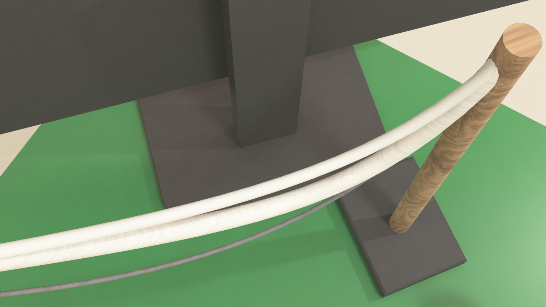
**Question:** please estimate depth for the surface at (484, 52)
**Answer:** roughly 1743 mm

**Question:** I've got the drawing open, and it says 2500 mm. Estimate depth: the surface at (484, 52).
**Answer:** 2500 mm

